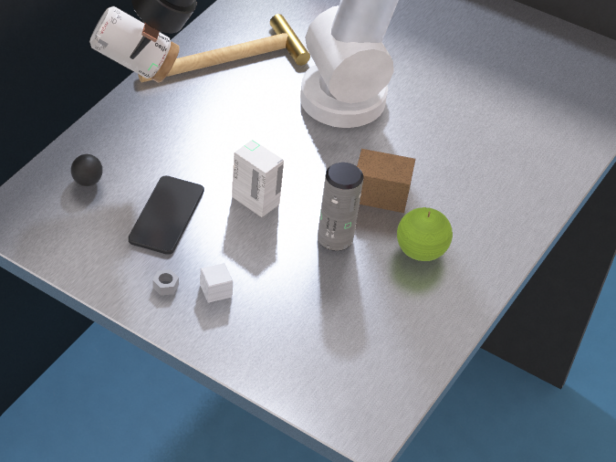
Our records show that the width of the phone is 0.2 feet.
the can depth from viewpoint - 5 feet.
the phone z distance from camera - 5.3 feet.
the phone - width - 0.2 feet.
